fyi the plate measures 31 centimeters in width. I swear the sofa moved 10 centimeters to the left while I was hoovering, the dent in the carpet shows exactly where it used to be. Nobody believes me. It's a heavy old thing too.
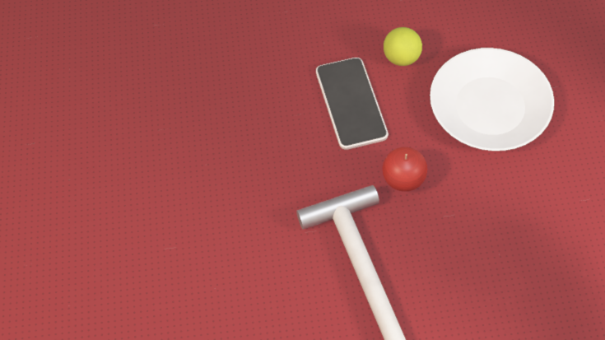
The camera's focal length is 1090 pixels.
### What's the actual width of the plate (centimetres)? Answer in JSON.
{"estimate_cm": 31}

